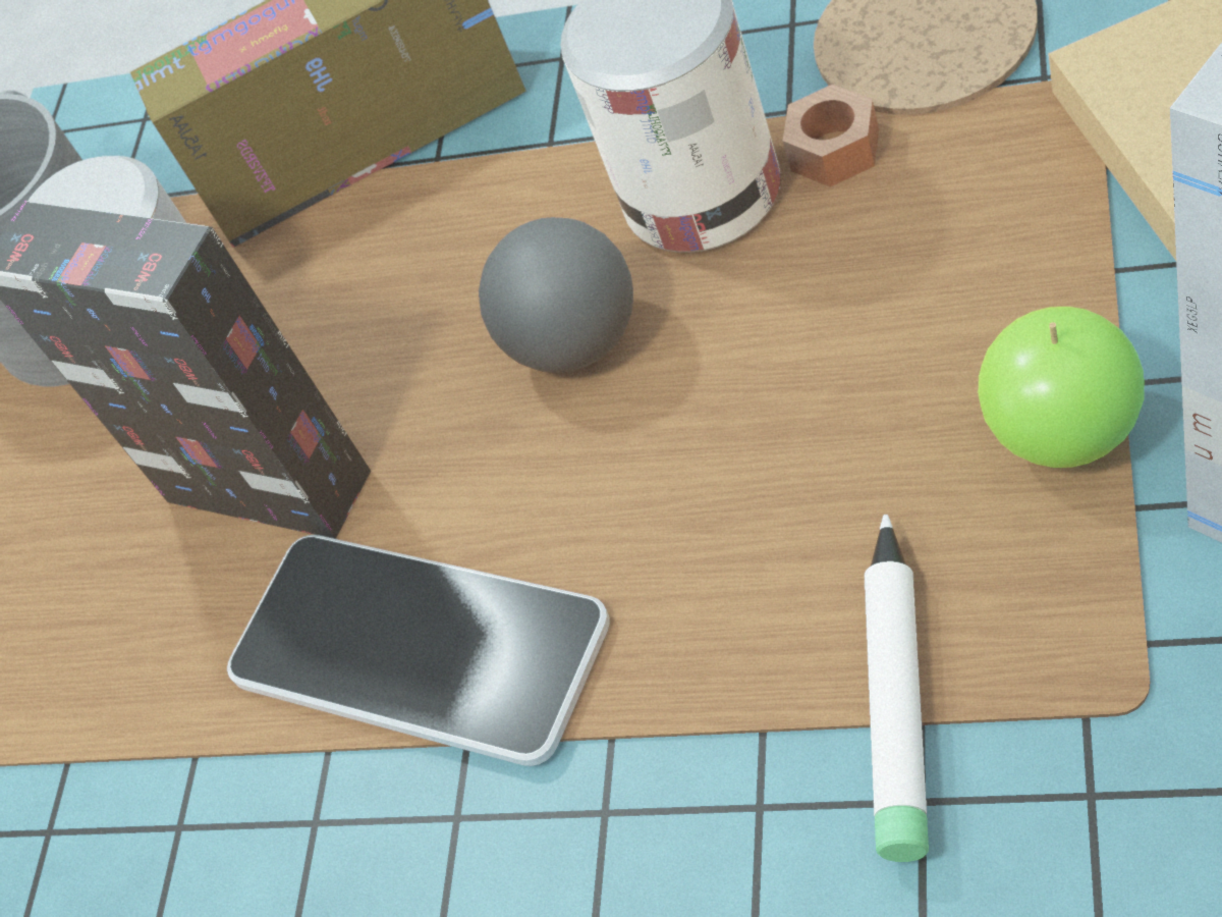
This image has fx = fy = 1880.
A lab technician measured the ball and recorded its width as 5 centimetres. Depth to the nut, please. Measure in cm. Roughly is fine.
66
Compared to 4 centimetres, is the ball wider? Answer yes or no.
yes
